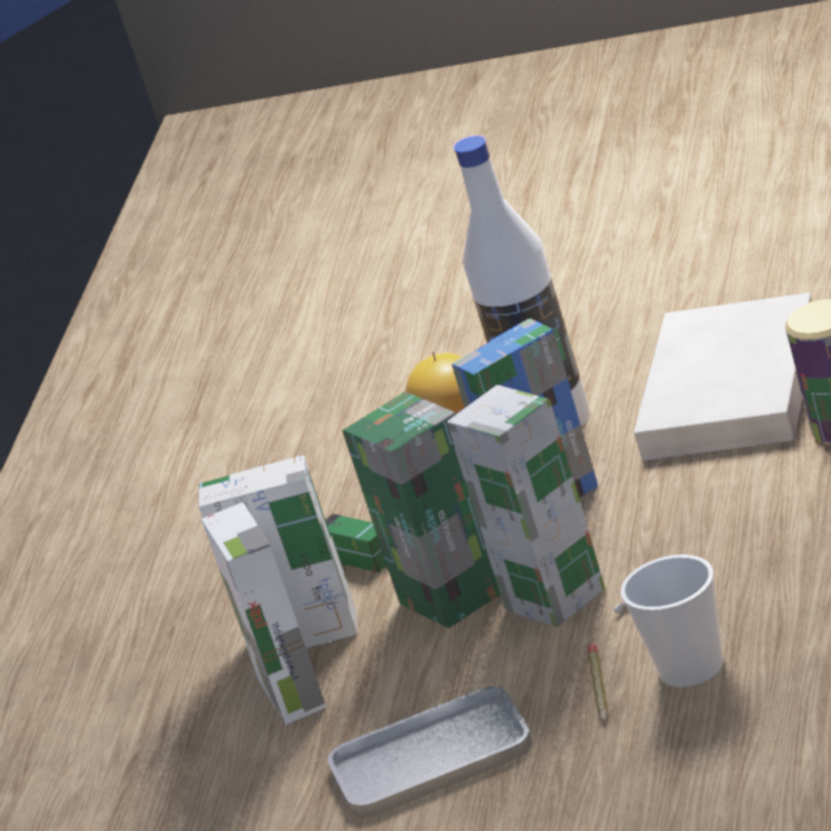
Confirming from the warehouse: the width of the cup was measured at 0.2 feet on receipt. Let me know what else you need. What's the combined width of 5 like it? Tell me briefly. That would be 1 foot.
